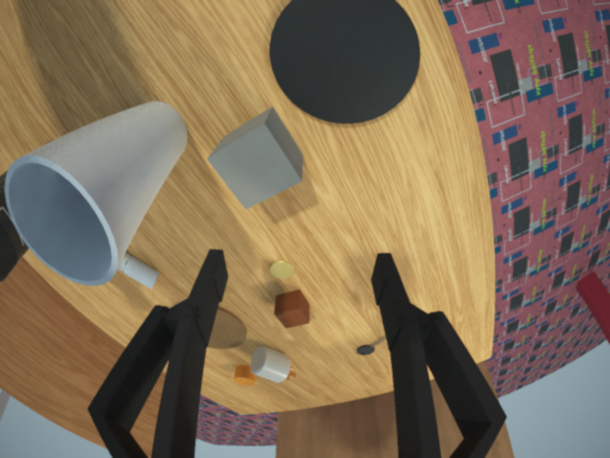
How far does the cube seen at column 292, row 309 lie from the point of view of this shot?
0.25 m
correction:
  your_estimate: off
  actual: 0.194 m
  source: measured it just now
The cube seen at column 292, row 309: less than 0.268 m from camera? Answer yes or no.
yes
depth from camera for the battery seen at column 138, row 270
0.185 m
